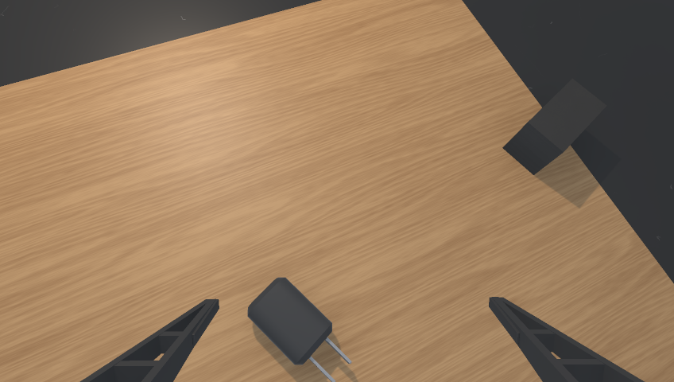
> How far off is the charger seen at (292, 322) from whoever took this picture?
0.216m
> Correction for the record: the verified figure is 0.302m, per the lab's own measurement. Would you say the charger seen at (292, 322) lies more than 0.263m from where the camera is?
yes
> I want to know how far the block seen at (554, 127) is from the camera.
0.371m
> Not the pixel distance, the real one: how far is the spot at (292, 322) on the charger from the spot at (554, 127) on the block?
0.284m
